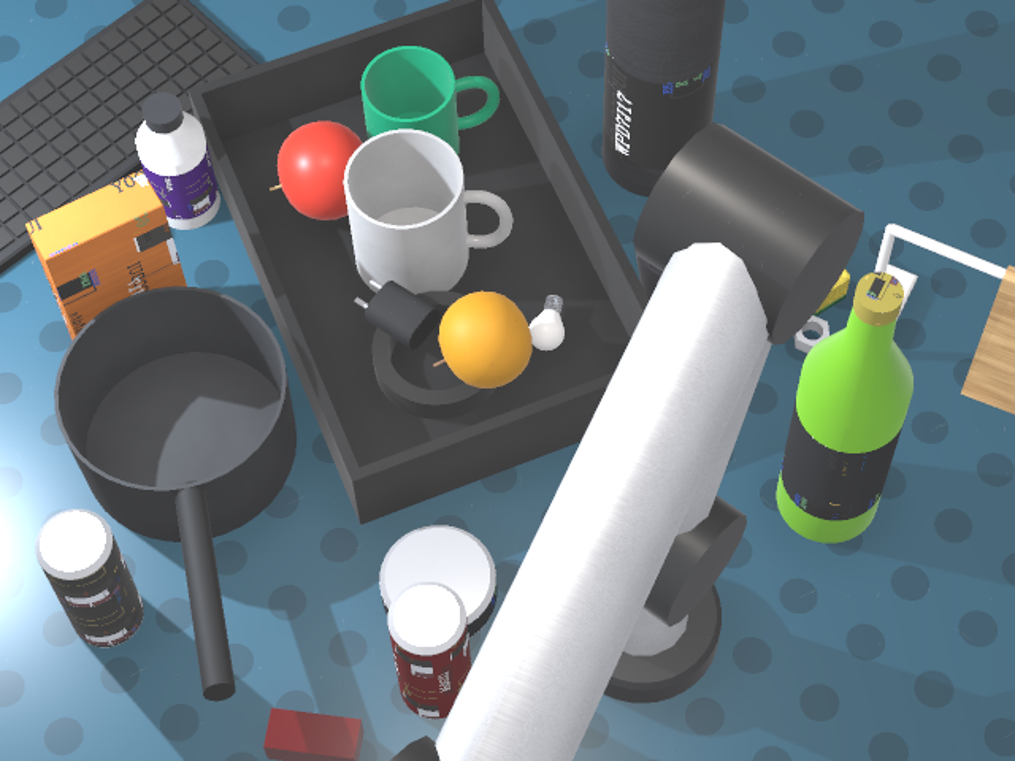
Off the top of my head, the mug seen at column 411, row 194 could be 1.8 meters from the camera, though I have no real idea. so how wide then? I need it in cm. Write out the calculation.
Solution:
Distance from the camera: about 166.0 cm
Edges: (351, 158), (464, 271)
Size in pixels = sqrt((464 - 351)^2 + (271 - 158)^2) = 160 px
Focal length: about 2130 px
Physical size = distance from the camera * size in pixels / focal length = 166.0 * 160 / 2130 = 12.5 cm
